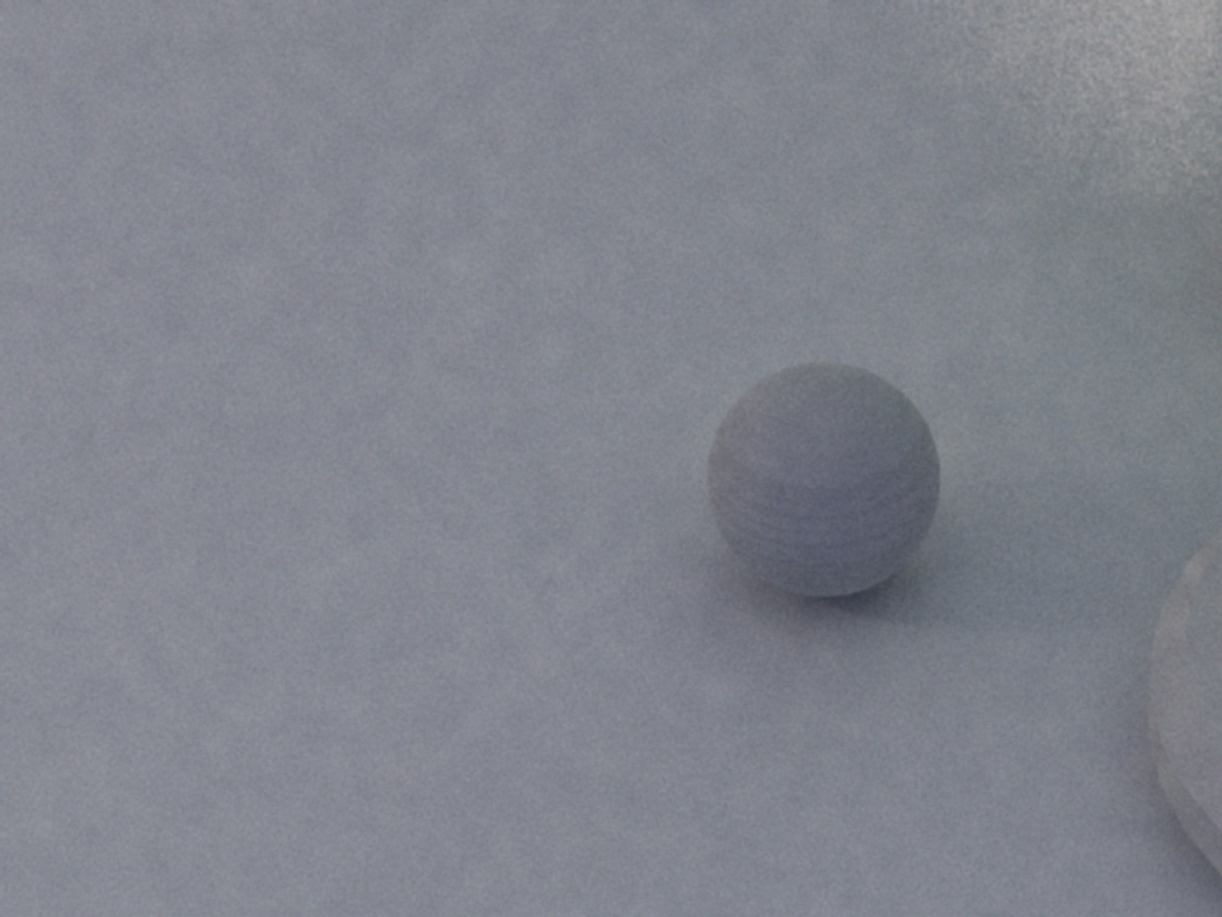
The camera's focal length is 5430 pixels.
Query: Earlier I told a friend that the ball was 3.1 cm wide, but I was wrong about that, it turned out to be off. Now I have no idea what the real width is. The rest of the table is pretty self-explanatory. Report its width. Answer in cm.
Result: It measures about 3.5 cm.
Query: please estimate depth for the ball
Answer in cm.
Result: I'd estimate 80.7 cm.
